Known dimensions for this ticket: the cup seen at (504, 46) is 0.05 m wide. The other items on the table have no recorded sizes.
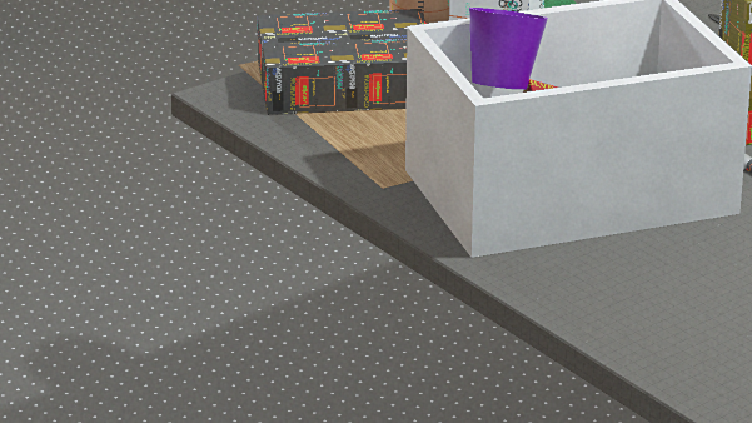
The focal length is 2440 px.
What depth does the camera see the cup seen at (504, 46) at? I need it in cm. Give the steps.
Real size ≈ 5.0 cm (as stated)
Opposite edges: (471, 45), (537, 53)
Size in pixels = √((537 − 471)² + (53 − 45)²) = 66 px
Distance from the camera = focal length × real size ÷ size in pixels = 2440 × 5.0 ÷ 66 = 184.8 cm
